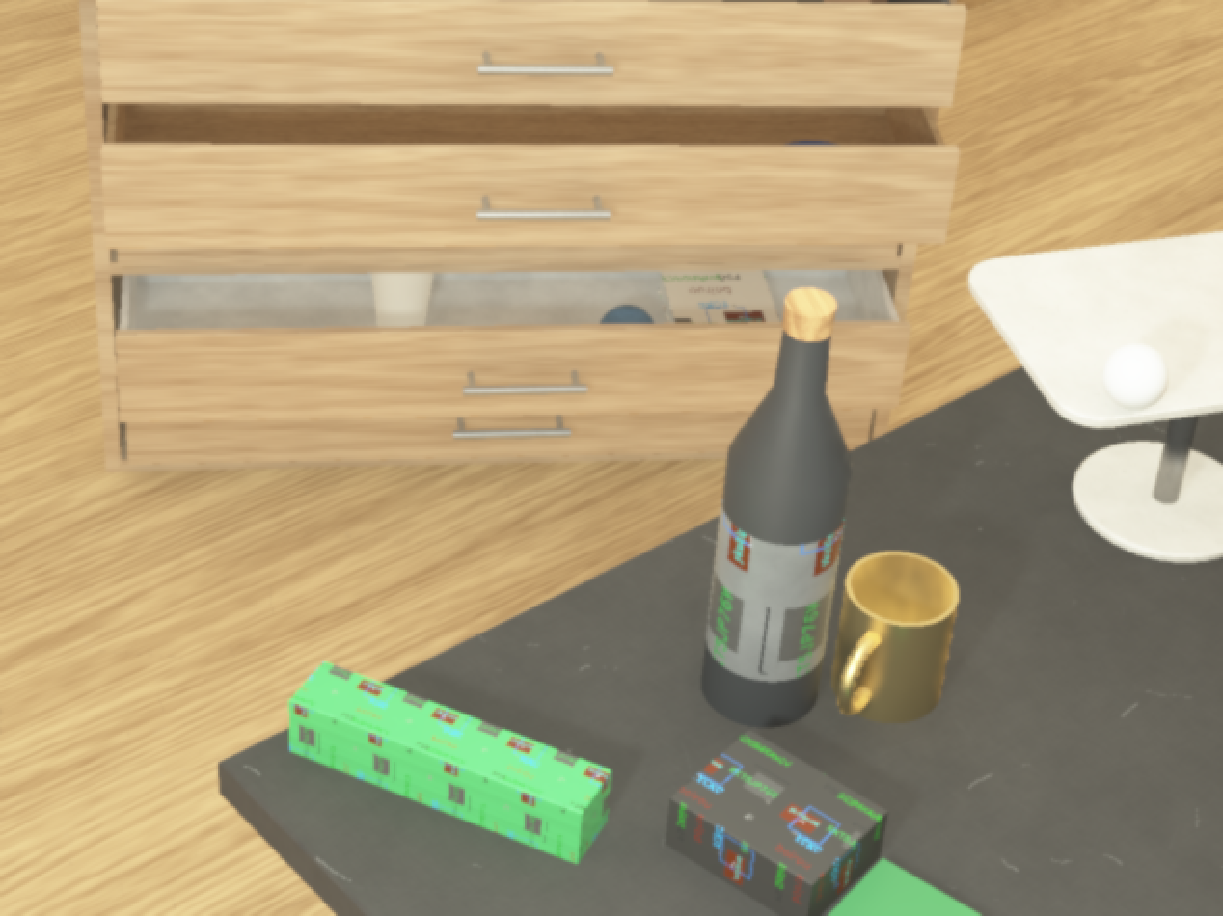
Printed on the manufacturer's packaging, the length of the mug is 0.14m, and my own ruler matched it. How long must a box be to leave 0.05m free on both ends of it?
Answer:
That would be 0.24m.
